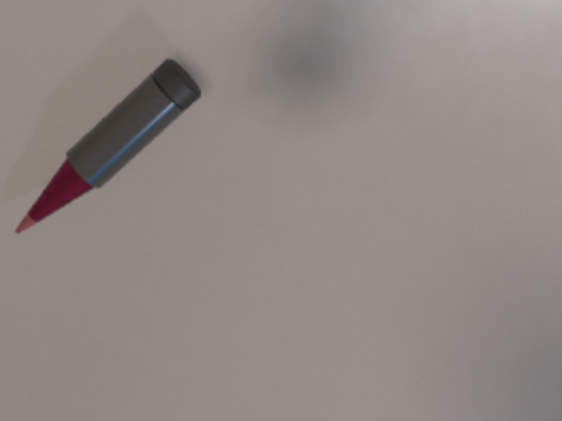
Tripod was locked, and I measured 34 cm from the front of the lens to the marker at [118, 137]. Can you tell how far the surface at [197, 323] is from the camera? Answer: 37 cm.
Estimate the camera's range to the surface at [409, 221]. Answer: 35.9 cm.
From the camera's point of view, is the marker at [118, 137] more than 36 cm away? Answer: No.
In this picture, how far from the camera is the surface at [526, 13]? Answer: 34.3 cm.
